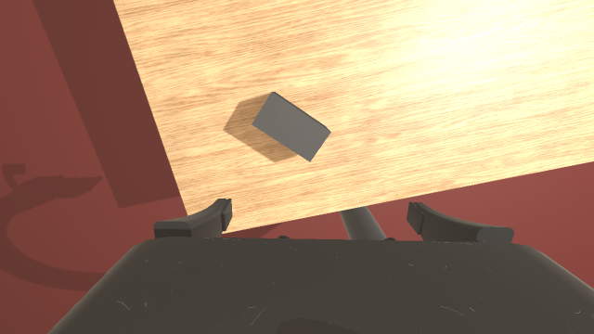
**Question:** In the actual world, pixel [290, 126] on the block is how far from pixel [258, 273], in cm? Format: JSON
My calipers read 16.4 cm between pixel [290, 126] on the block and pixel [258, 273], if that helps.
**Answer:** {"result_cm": 16.4}

